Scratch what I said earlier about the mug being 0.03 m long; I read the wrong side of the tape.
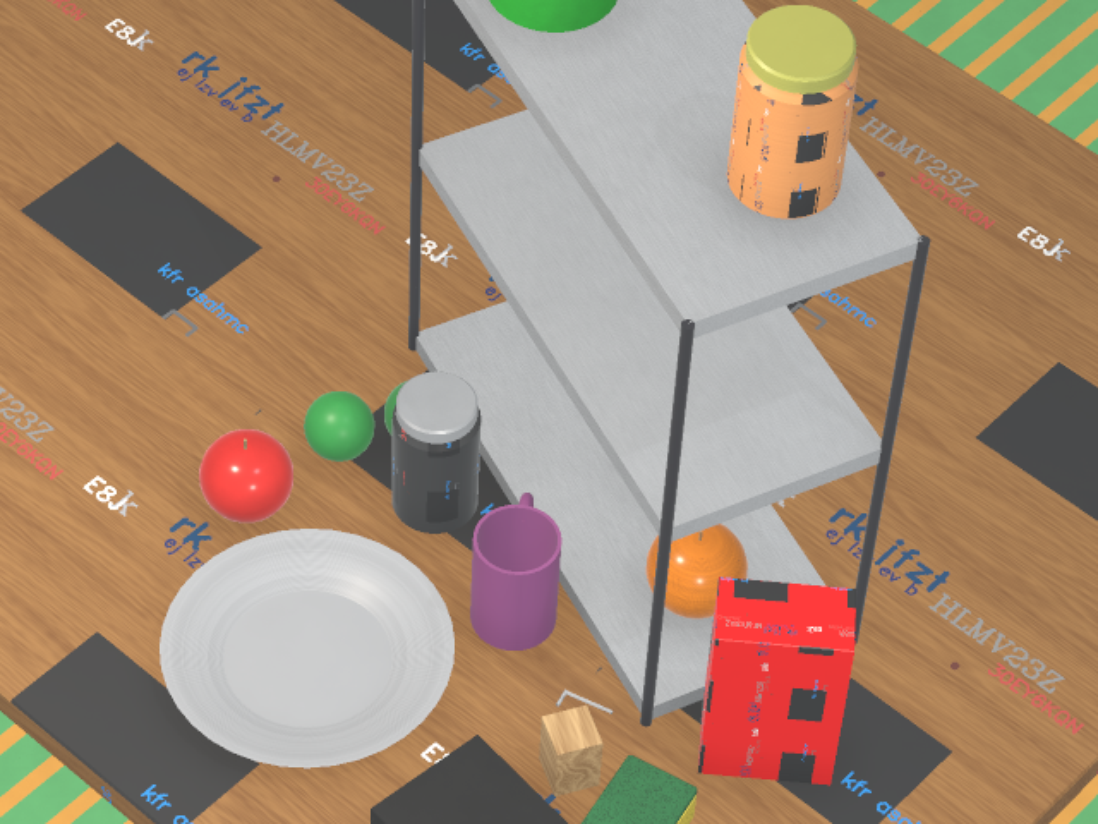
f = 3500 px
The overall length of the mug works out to 0.11 m.
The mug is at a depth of 2.64 m.
